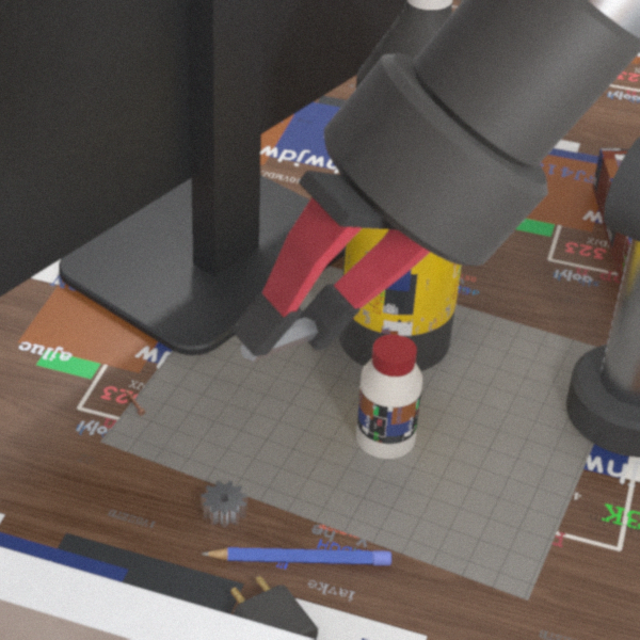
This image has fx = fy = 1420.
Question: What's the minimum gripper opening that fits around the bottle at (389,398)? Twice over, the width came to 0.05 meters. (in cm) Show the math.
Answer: Actual size = 5.0 cm (as stated)
Answer: 5.0 cm
